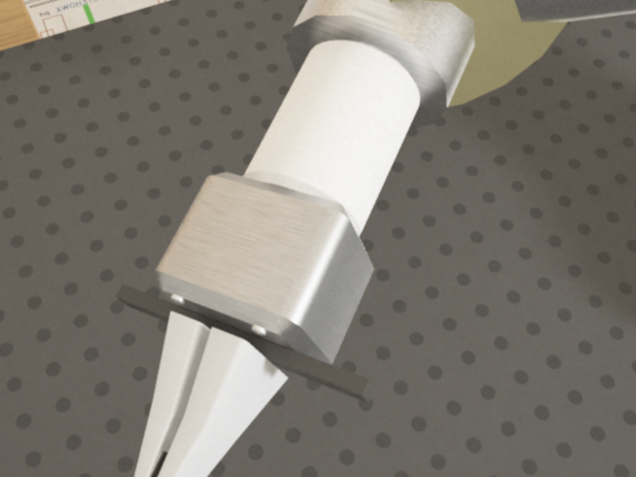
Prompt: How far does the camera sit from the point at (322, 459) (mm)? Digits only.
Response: 359

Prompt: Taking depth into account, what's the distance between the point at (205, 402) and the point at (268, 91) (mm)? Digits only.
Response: 286

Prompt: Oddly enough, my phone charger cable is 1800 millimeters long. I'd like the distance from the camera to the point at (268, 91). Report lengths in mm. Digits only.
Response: 466

